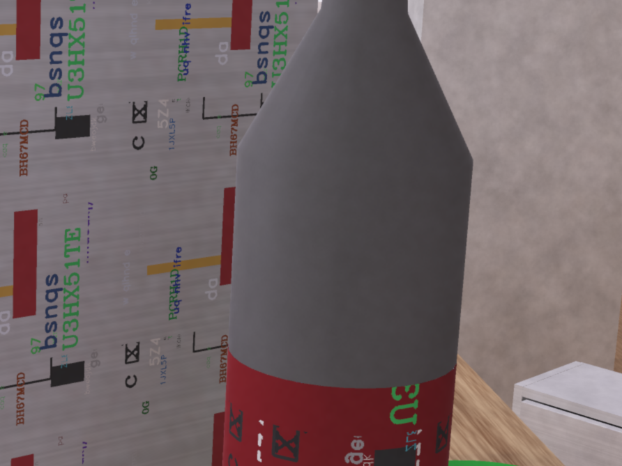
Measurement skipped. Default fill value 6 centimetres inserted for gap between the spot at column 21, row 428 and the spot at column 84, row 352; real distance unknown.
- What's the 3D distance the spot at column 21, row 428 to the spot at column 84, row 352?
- Taking depth into account, the spot at column 21, row 428 and the spot at column 84, row 352 are 5 centimetres apart.
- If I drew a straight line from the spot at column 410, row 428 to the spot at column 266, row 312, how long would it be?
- In the real scene, the spot at column 410, row 428 and the spot at column 266, row 312 are separated by 7 centimetres, point to point.
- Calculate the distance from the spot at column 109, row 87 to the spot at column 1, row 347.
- In the real scene, the spot at column 109, row 87 and the spot at column 1, row 347 are separated by 13 centimetres, point to point.
